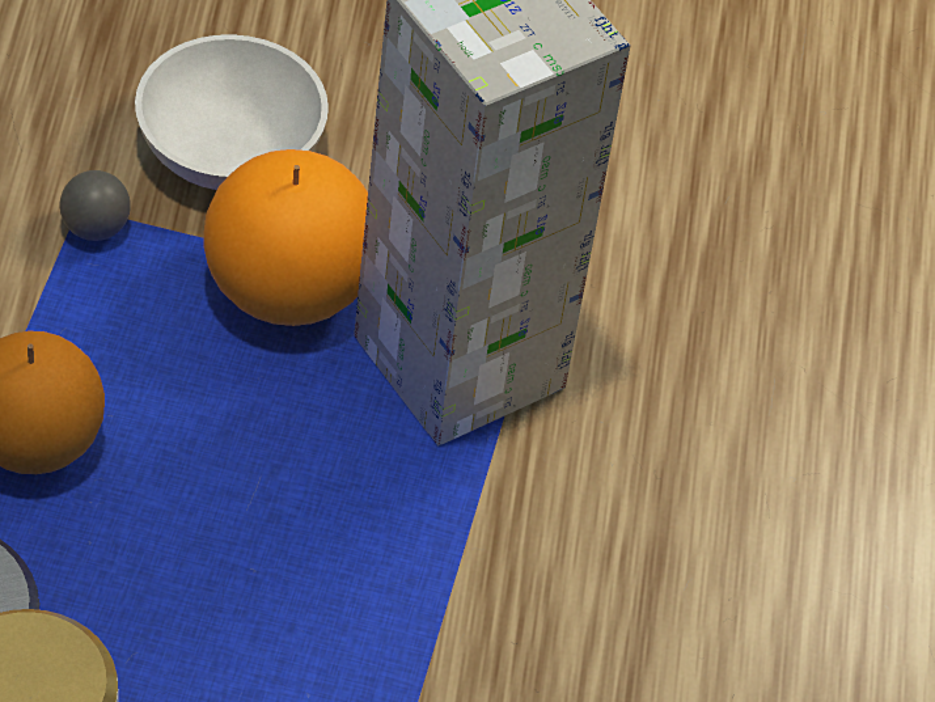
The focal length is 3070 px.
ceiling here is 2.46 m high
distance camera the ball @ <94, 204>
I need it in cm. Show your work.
Actual size: about 3.1 cm
Edge pixels: (60, 205), (130, 205)
Size in the image = 130 - 60 = 70 px
Depth = focal length * actual size / size in the image = 3070 * 3.1 / 70 = 136.0 cm
